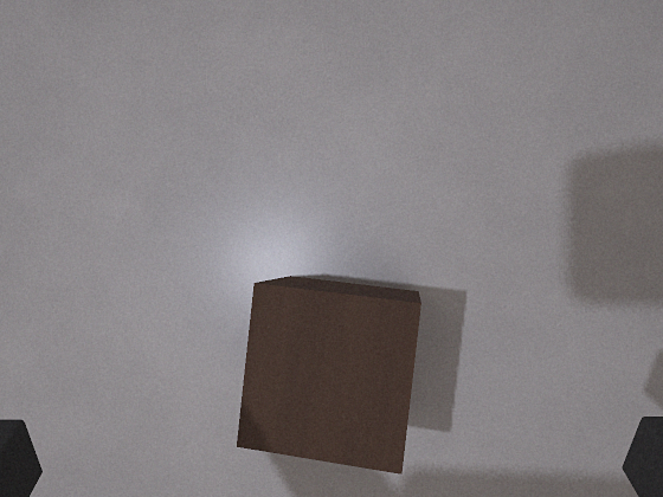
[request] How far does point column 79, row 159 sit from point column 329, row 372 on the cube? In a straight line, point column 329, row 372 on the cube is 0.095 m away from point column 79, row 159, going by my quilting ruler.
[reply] 0.095 m
